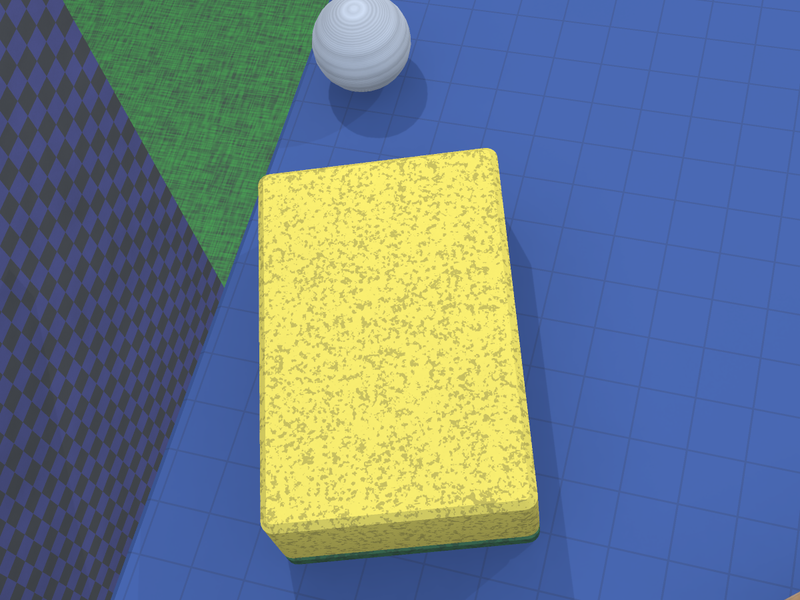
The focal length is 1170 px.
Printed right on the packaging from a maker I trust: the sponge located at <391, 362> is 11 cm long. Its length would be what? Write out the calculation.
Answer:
Actual span ≈ 11.0 cm (given)
So the length is 11.0 cm.
